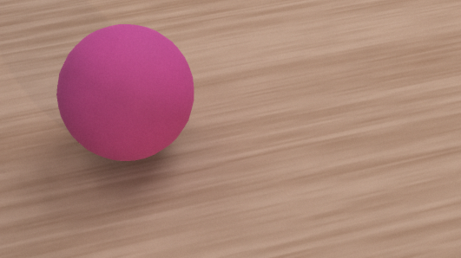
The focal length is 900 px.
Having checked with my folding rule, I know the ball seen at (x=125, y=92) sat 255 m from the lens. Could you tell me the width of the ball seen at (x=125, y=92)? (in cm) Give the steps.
255 m can't be right, so I'll go by the picture.
Depth: about 25.5 cm
Edges: (56, 92), (193, 92)
Apparent size = 193 - 56 = 137 px
Actual size = depth * apparent size / focal length = 25.5 * 137 / 900 = 3.9 cm
